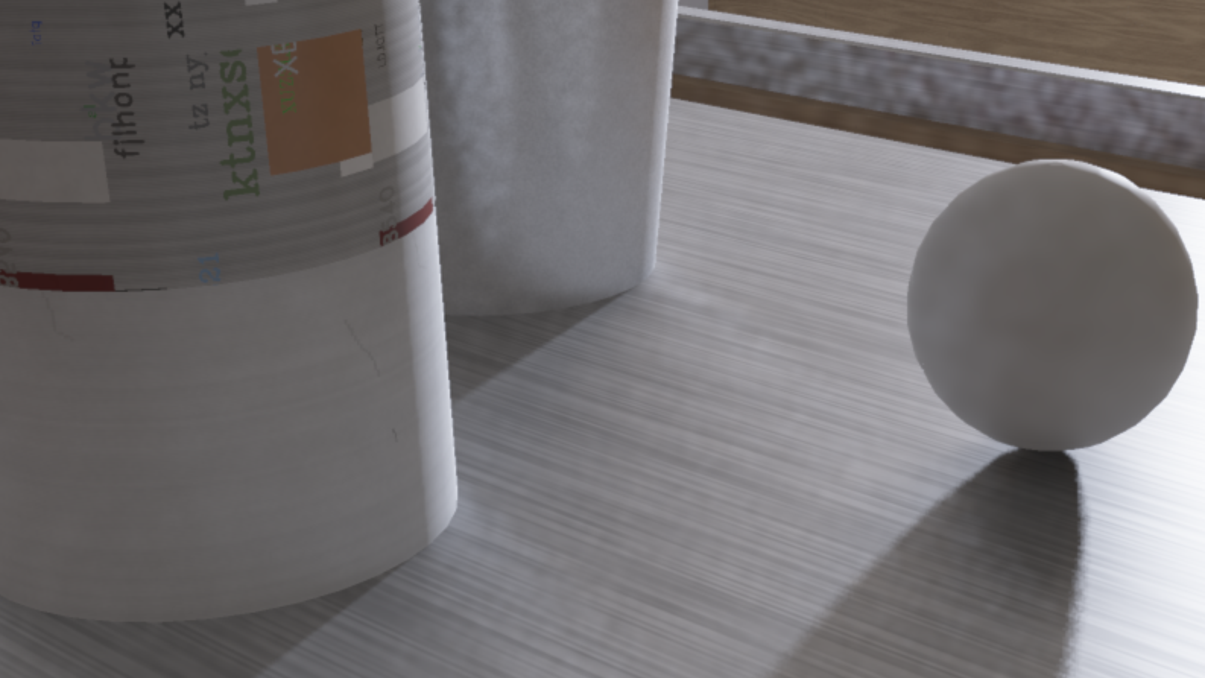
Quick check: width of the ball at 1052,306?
Just about 3.8 cm.

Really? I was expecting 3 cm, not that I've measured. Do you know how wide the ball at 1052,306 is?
Roughly 3.8 cm.

